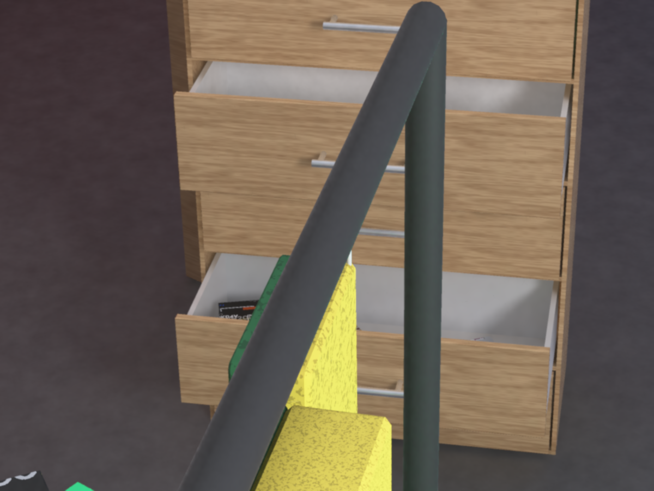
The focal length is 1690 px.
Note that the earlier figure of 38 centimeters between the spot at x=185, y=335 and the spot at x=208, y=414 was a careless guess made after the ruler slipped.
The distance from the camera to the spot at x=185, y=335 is 243.1 centimeters.
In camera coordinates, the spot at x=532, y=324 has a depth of 260.9 centimeters.
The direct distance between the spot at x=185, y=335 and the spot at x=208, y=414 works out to 35.1 centimeters.
